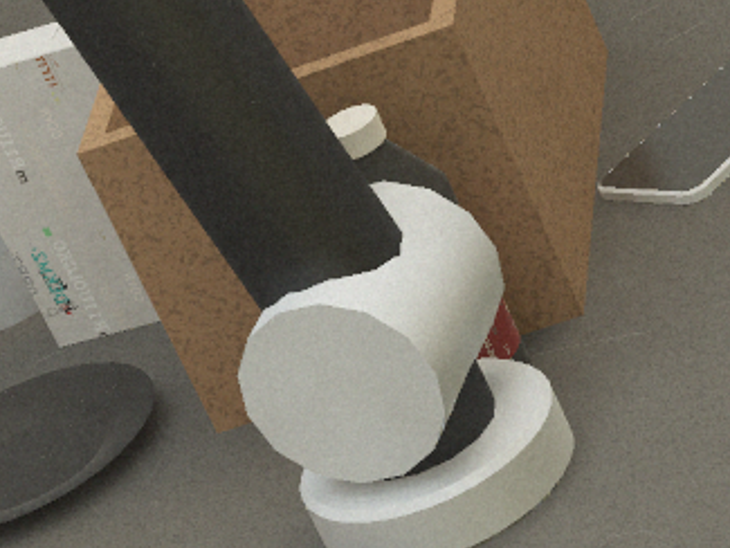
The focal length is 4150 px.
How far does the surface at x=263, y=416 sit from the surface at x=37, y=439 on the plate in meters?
Around 0.31 m.
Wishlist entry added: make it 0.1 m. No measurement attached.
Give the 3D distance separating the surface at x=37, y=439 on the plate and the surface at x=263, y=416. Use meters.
roughly 0.31 m
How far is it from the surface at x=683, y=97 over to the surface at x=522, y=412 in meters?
They're about 0.36 m apart.
